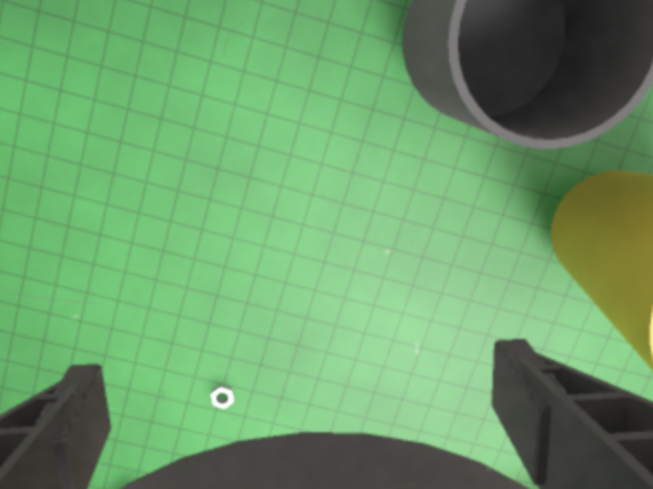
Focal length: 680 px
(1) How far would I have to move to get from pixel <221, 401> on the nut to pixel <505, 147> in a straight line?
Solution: Roughly 17.8 centimetres.
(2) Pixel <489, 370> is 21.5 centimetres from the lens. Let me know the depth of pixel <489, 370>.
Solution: 21.5 centimetres.
